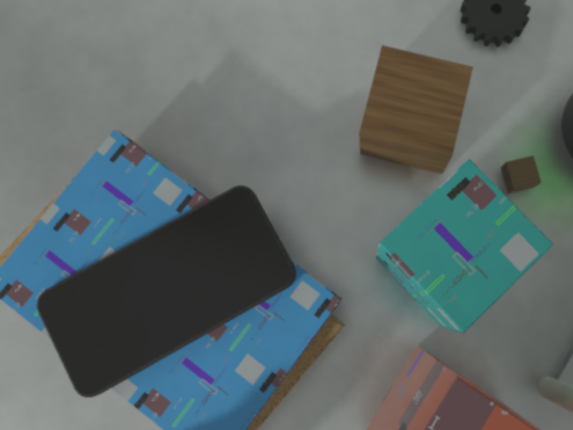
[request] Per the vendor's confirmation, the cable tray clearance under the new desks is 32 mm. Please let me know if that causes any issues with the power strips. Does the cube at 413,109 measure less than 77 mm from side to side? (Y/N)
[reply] Y
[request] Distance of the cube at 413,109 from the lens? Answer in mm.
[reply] approx. 459 mm
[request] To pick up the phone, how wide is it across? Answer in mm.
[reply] approx. 73 mm
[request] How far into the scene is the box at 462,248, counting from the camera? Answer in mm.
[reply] approx. 383 mm
